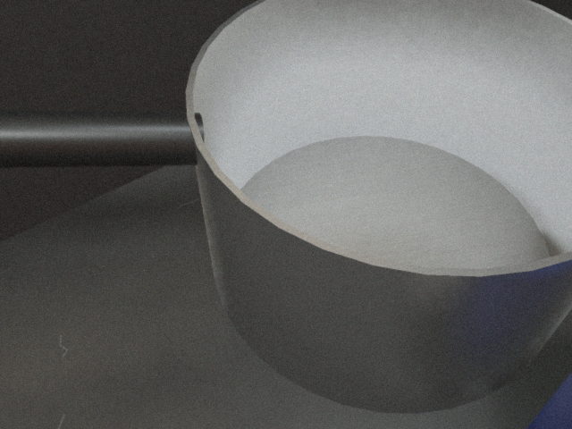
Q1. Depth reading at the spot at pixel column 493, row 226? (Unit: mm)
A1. 357

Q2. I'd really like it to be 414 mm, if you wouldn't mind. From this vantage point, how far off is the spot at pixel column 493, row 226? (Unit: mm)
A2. 357

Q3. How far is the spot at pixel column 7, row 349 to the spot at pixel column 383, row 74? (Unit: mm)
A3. 260

